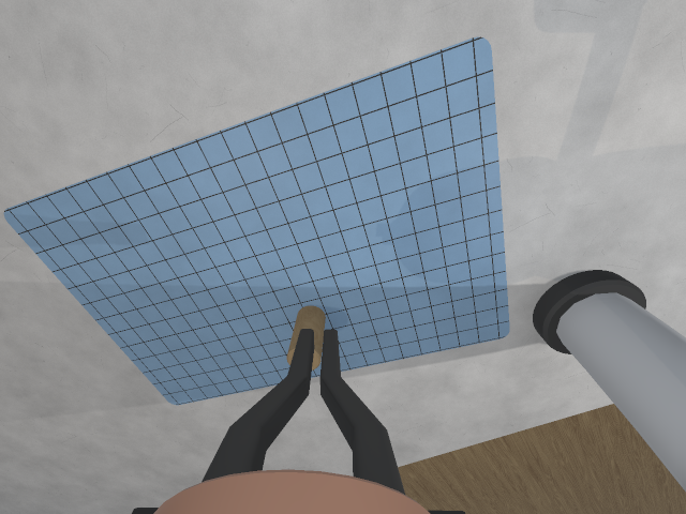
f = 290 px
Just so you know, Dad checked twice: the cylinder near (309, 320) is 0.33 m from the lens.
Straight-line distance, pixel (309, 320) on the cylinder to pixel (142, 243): 0.21 m.
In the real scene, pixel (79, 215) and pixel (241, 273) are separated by 0.18 m, point to point.
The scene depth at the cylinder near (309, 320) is 0.33 m.
